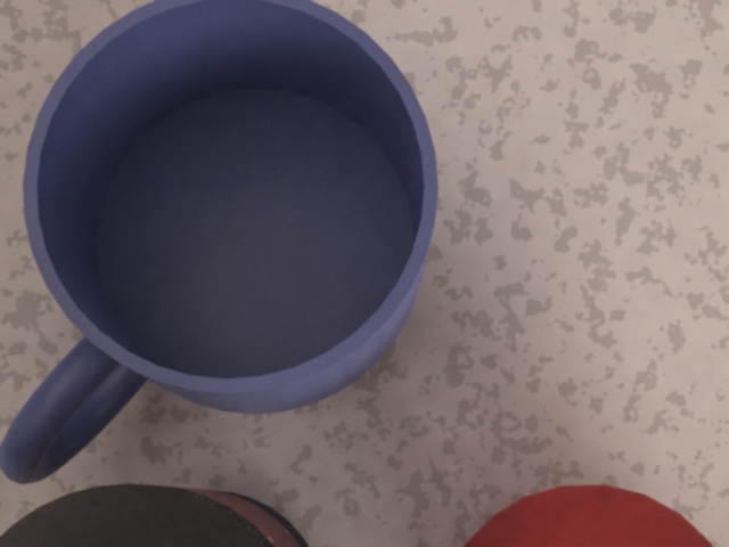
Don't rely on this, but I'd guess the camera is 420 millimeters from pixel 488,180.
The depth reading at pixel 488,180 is 406 millimeters.
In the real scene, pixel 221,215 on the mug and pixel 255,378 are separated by 89 millimeters, point to point.
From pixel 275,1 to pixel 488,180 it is 96 millimeters.
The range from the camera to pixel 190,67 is 378 millimeters.
